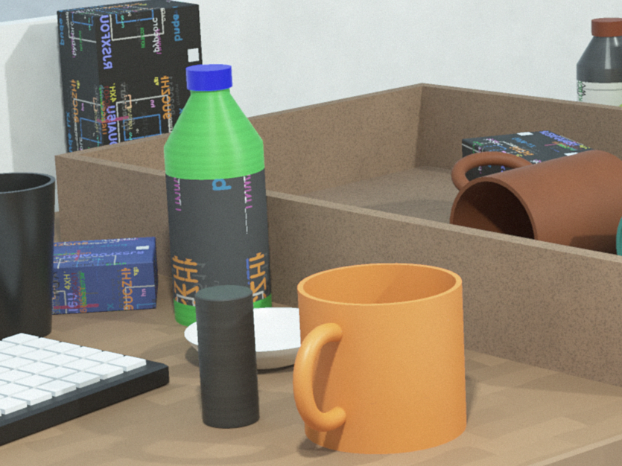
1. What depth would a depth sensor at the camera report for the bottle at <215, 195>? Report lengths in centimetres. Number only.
133.6
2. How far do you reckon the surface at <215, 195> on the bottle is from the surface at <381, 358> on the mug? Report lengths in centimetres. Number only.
28.2
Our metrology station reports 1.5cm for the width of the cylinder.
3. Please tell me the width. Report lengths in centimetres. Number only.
1.5
